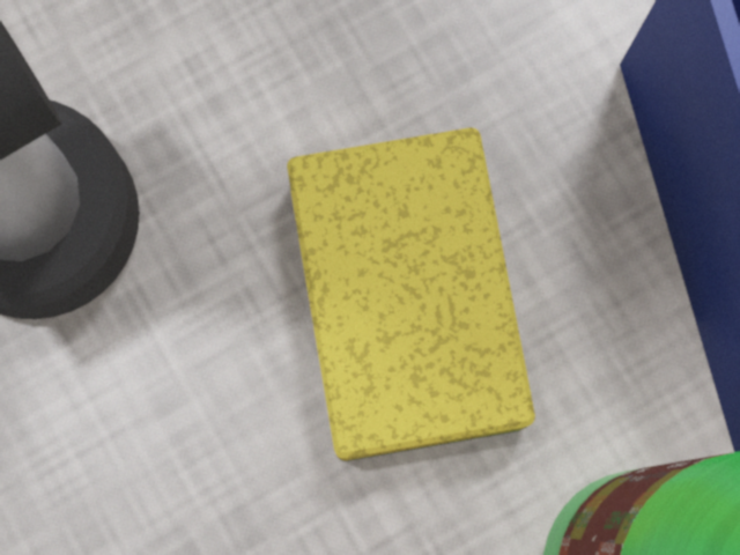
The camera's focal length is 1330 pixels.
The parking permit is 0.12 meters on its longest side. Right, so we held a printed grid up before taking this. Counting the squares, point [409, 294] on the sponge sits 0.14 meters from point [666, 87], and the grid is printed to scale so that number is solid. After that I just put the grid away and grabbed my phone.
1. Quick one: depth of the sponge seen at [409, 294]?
about 0.569 meters
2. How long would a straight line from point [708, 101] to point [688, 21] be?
about 0.032 meters
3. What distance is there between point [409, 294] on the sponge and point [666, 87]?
0.14 meters
